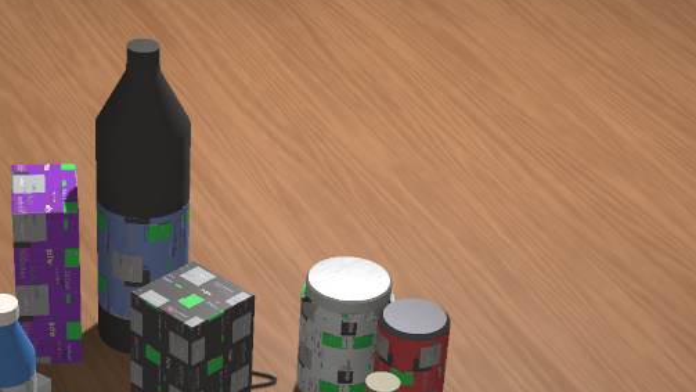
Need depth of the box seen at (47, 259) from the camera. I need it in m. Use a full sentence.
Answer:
The distance between the lens and the box seen at (47, 259) is 1.61 m.
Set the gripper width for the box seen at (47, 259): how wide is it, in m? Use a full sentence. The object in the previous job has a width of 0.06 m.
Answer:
The box seen at (47, 259) has a width of 0.06 m.
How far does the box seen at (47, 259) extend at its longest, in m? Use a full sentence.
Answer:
The span of the box seen at (47, 259) along its longest direction is 0.19 m.
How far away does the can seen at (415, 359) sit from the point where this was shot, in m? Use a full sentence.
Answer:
The depth of the can seen at (415, 359) is 1.56 m.
